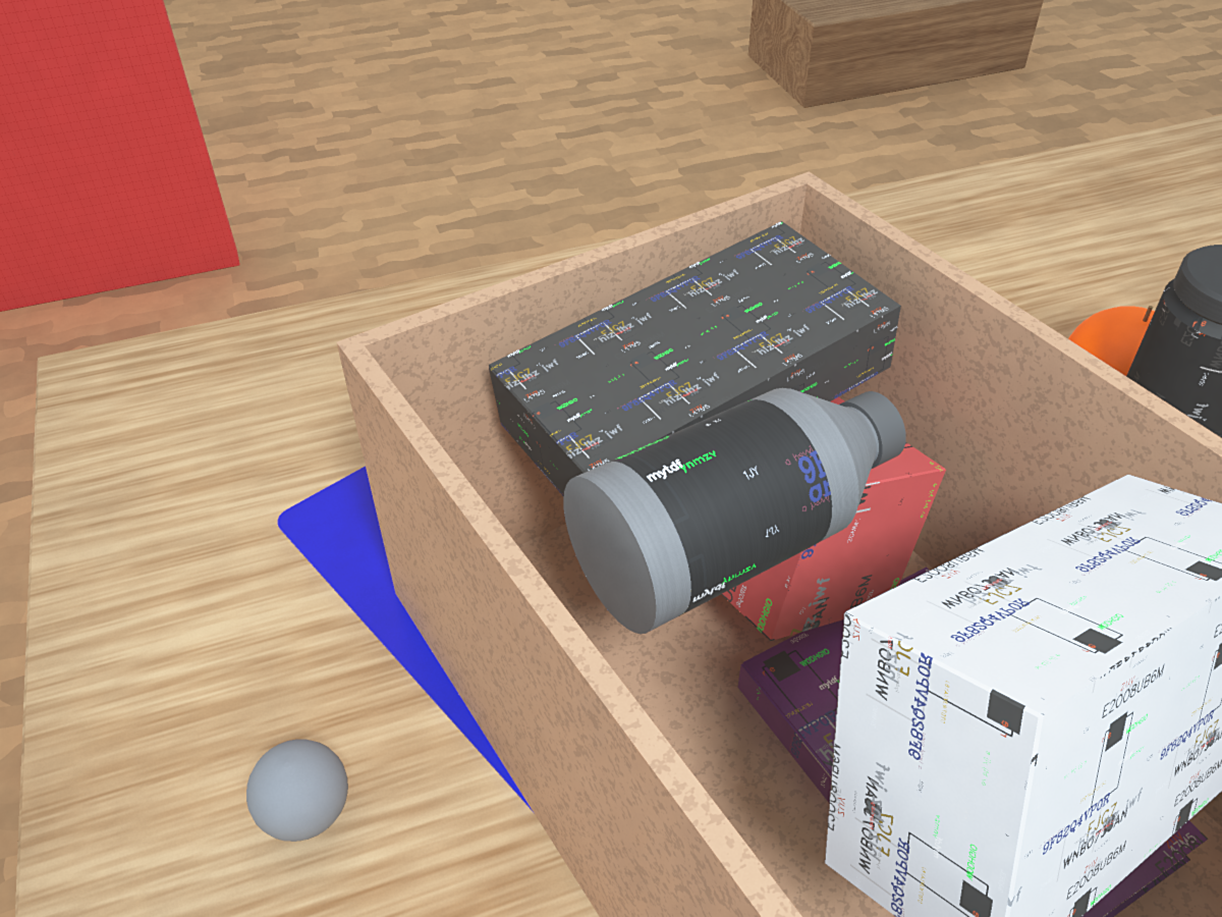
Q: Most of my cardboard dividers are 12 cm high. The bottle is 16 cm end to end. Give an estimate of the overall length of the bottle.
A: 16 cm
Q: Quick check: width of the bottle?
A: 7 cm
